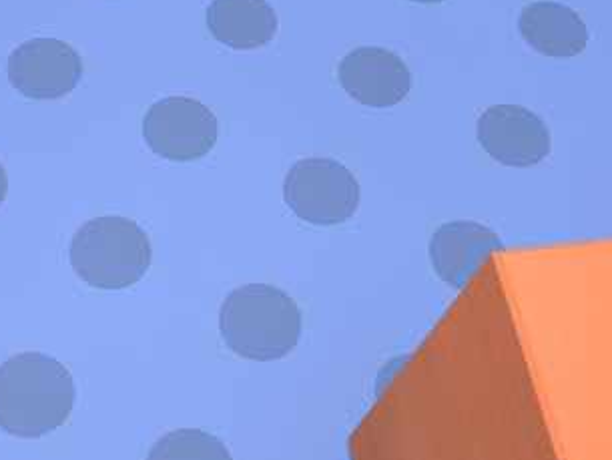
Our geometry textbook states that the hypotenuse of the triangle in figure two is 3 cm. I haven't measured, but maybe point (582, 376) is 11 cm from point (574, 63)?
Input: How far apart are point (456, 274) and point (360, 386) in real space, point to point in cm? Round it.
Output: 3
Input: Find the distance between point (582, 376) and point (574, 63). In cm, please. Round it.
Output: 14
